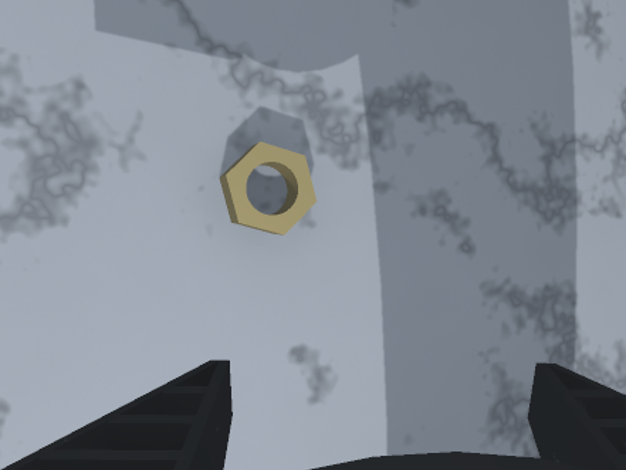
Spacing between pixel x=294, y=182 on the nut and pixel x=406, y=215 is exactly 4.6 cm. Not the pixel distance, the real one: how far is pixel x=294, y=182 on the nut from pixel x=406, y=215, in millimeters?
46 millimetres
